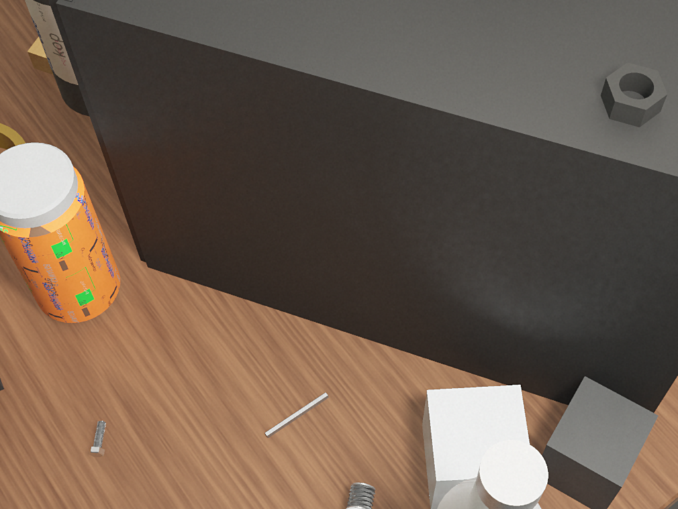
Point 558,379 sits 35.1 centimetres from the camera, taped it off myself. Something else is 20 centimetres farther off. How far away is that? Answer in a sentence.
That would be 55.1 centimetres.

